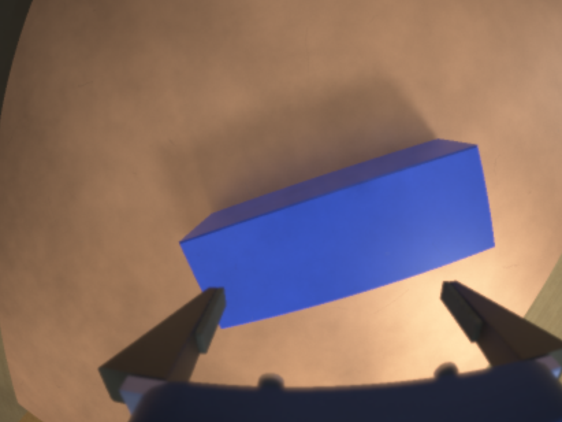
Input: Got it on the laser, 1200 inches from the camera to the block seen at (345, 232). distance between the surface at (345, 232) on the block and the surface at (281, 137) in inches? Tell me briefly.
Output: 3.2 inches or so.
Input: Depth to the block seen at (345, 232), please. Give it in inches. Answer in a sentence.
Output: It looks closer to 6 inches, so I'd double-check that 1200 inches.
